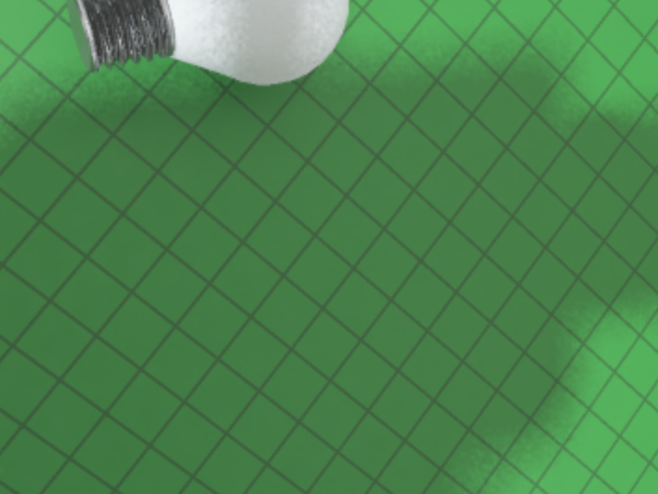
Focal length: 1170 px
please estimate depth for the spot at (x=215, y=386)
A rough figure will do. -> 19 centimeters.
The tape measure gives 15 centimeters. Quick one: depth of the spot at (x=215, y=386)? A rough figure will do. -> 15 centimeters.
